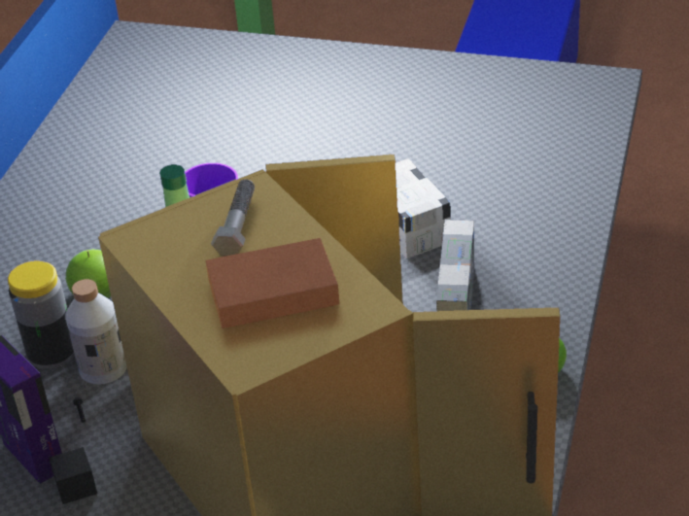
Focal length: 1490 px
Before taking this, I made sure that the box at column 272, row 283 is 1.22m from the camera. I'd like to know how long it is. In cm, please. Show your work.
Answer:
Depth = 122.0 cm, as given
Edges: (213, 294), (332, 270)
Span in pixels = √((332 − 213)² + (294 − 270)²) = 121 px
Physical span = depth × span in pixels ÷ focal length = 122.0 × 121 ÷ 1490 = 9.9 cm
